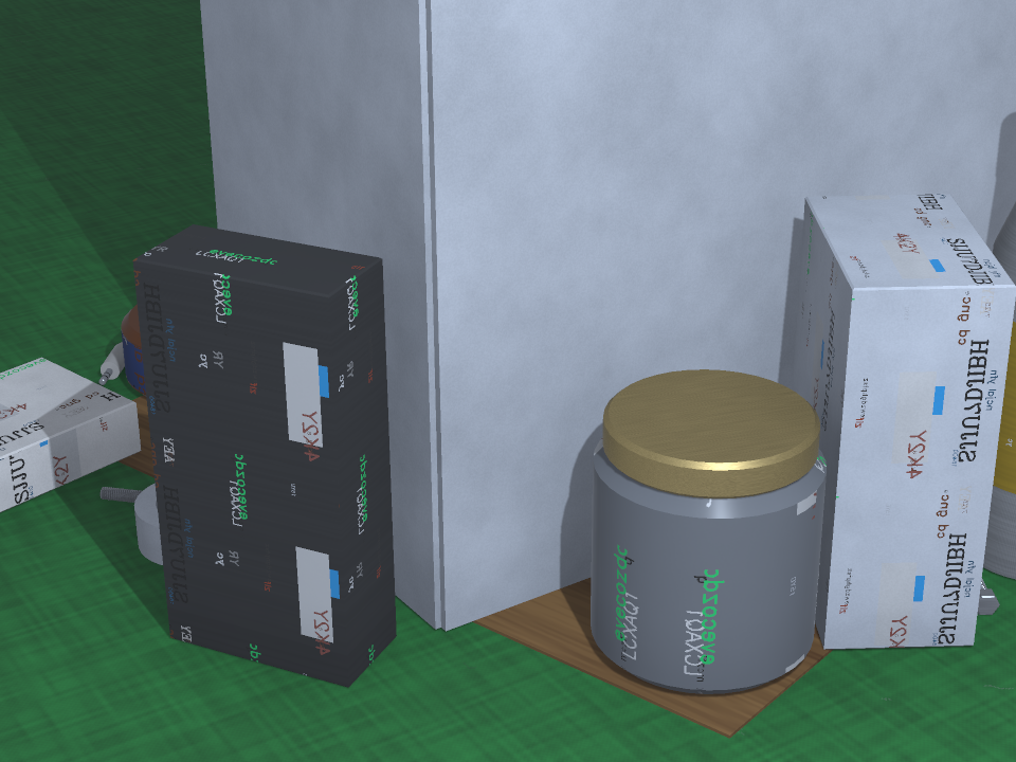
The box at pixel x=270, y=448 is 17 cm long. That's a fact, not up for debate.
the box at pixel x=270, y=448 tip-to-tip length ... 17 cm
